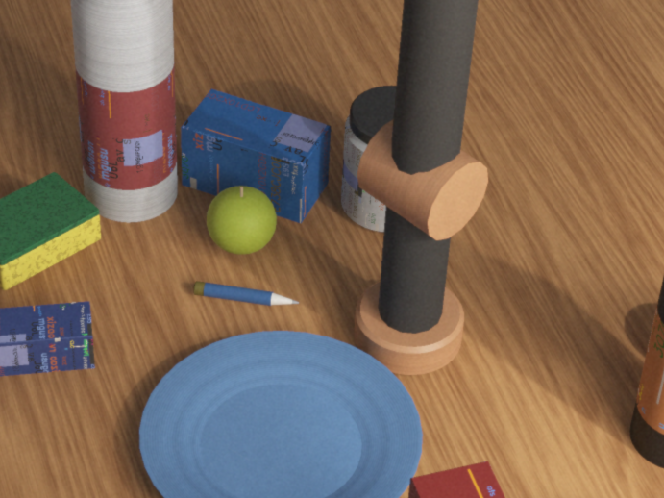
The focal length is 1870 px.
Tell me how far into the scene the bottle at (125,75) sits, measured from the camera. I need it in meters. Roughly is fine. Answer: Roughly 1.6 m
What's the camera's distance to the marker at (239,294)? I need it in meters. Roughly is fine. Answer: Roughly 1.7 m
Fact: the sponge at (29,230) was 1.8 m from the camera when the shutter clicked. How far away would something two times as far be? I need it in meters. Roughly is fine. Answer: 3.6 m
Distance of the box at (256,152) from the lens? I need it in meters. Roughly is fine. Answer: Roughly 1.8 m
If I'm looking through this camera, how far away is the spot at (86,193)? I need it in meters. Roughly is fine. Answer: Roughly 1.9 m
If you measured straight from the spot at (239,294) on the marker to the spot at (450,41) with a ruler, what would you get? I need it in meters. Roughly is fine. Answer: Roughly 0.4 m
